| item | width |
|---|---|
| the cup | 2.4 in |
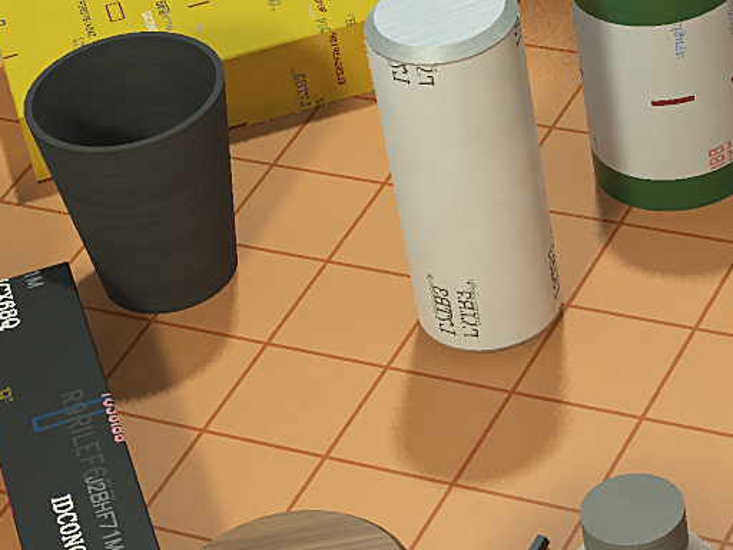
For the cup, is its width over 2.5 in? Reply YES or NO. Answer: NO.
